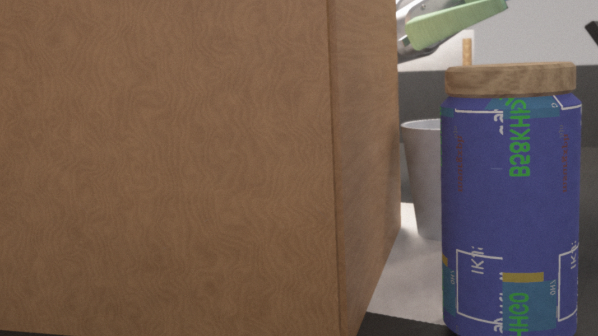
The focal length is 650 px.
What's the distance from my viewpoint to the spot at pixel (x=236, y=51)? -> It's 32 cm away.
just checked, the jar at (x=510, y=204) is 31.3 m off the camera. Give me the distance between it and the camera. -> I think there's been a mix-up: it looks like 31.3 cm, not 31.3 m.
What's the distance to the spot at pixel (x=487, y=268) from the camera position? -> About 32.3 cm.
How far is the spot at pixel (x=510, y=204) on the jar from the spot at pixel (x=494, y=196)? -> That's roughly 0.8 cm.
